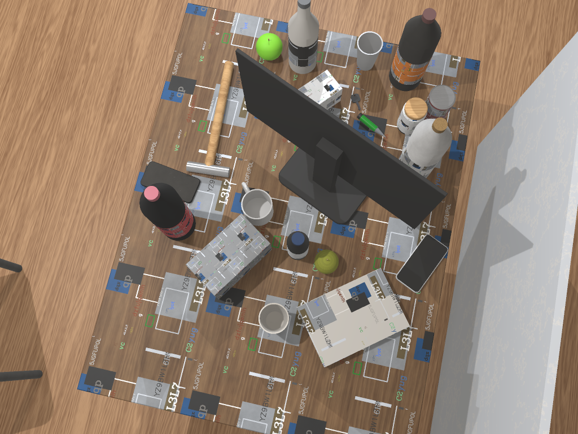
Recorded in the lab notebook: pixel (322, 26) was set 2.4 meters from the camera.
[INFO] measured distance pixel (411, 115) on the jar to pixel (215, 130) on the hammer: 0.5 meters
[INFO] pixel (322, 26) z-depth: 2.4 meters
